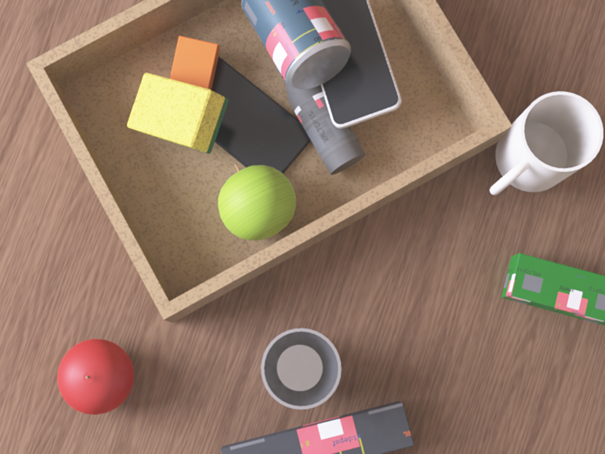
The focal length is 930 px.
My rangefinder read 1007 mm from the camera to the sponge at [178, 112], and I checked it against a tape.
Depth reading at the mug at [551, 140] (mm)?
around 1103 mm
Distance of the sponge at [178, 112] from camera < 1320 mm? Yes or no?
yes
